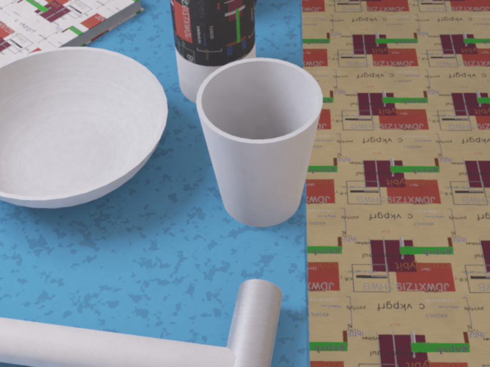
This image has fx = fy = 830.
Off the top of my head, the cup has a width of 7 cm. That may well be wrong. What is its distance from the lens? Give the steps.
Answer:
Real span ≈ 6.9 cm
Edge pixels: (202, 128), (310, 153)
Span in the image = √((310 - 202)² + (153 - 128)²) = 111 px
Distance from the camera = focal length × real span / span in the image = 830 × 6.9 / 111 = 51.6 cm
